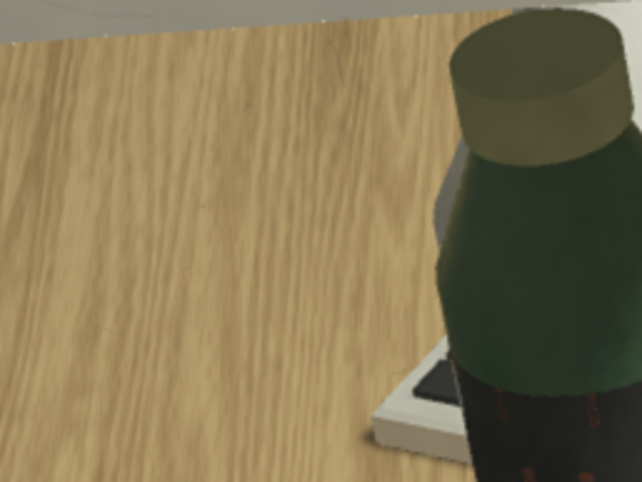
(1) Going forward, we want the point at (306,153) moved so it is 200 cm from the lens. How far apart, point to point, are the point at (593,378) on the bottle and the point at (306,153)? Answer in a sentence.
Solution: A string stretched from the point at (593,378) on the bottle to the point at (306,153) would measure 74.8 cm.
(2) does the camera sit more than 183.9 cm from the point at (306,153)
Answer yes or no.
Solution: No.
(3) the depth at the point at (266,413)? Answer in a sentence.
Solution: The point at (266,413) has a depth from the camera of 147.2 cm.
